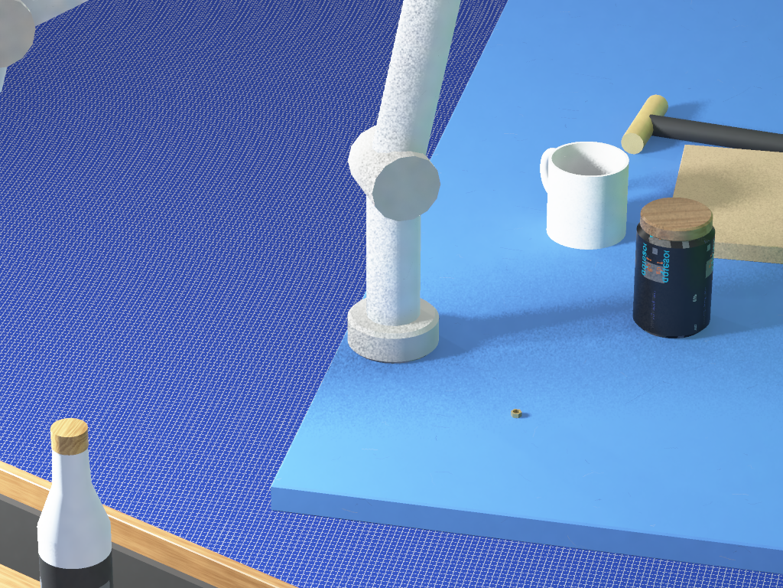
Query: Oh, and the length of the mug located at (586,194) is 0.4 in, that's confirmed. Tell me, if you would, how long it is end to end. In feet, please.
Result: 0.4 in can't be right. It looks like about 0.4 ft.
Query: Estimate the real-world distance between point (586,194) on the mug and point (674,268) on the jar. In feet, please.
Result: 0.7 ft
